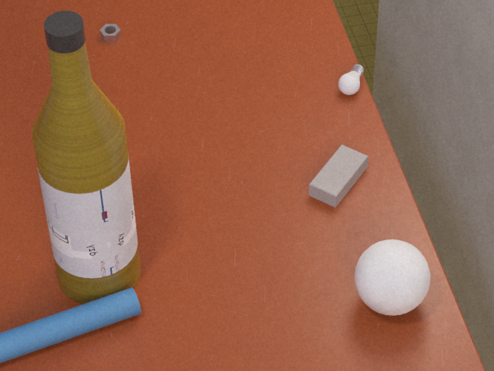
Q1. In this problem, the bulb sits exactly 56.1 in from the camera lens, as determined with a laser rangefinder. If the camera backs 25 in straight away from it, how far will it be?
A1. 81.1 in

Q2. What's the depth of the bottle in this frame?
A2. About 44.4 in

